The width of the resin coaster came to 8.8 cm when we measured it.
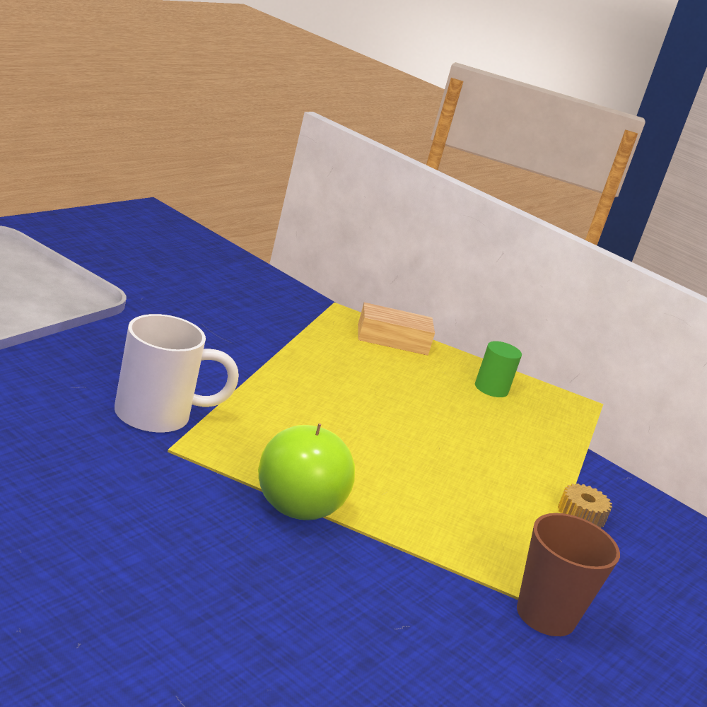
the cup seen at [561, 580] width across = 6 cm
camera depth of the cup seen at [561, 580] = 85 cm
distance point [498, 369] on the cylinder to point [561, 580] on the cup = 40 cm
